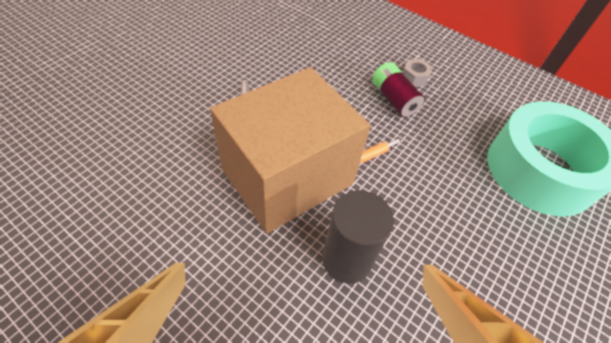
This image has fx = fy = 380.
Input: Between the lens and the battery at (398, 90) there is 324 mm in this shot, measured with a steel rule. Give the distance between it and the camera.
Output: 324 mm.
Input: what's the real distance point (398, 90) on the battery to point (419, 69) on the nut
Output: About 62 mm.
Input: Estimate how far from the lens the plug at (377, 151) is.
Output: About 302 mm.
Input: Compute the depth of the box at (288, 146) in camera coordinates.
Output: About 222 mm.
